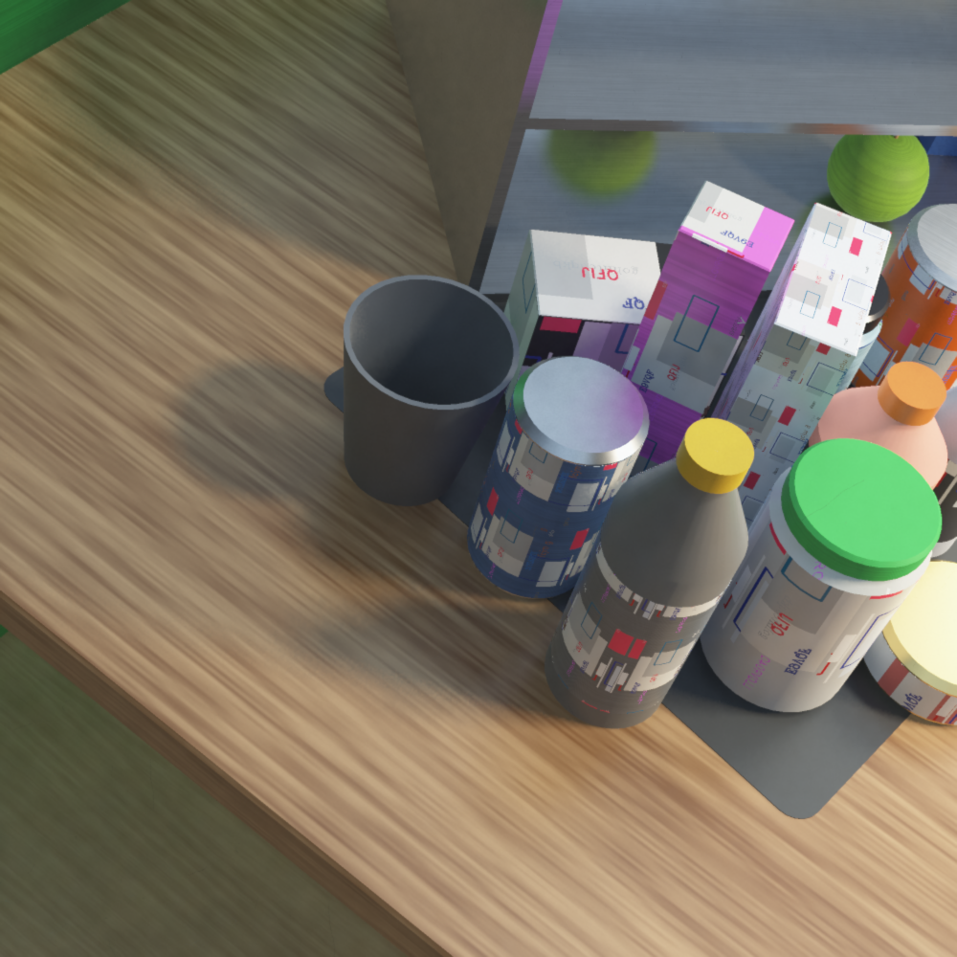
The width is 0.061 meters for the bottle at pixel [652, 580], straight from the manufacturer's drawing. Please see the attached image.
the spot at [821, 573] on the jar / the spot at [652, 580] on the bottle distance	0.087 meters
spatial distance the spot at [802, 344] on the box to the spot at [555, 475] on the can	0.128 meters
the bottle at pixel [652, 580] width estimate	0.061 meters
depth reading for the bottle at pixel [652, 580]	0.725 meters
